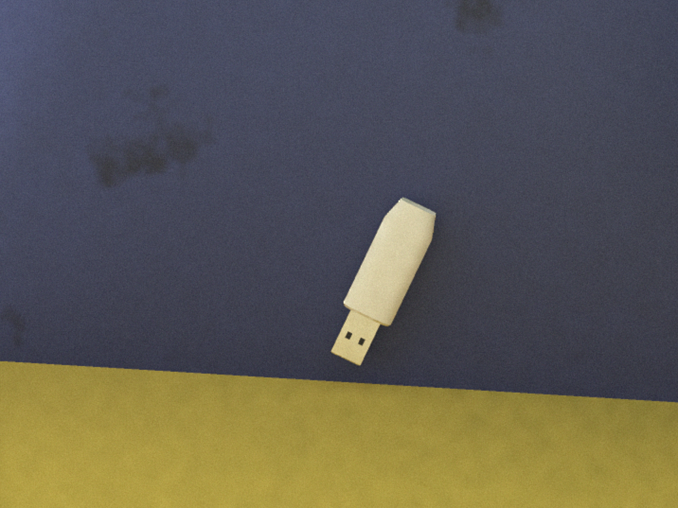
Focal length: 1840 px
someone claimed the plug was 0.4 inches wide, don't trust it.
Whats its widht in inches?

0.5 inches.

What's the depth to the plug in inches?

17.7 inches.

